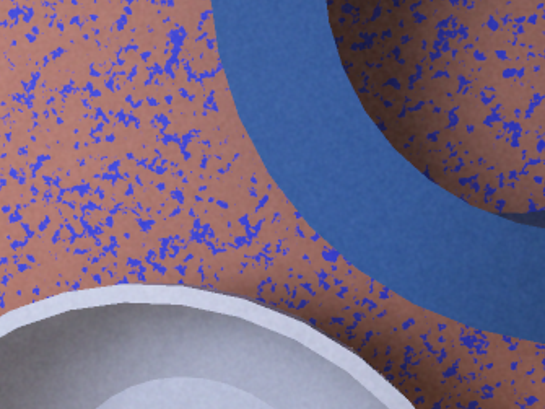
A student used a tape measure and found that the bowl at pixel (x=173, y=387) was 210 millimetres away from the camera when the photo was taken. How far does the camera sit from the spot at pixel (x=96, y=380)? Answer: Approx. 206 millimetres.
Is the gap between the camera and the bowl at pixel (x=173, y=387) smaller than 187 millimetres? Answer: No.
